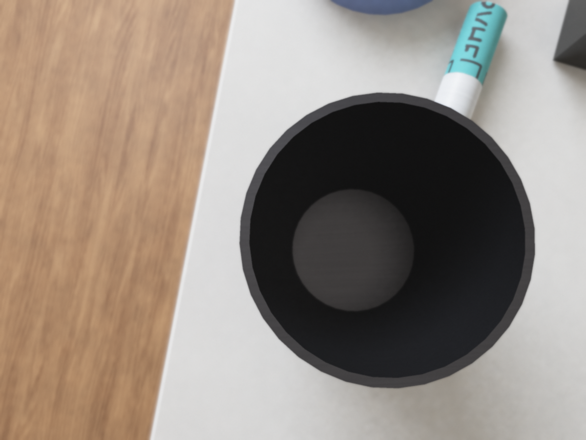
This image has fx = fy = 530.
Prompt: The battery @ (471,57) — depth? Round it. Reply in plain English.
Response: It's 24 centimeters away.

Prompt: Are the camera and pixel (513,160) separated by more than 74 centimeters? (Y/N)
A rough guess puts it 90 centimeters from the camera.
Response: N

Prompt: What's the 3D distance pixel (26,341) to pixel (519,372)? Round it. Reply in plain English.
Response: That's roughly 112 centimeters.

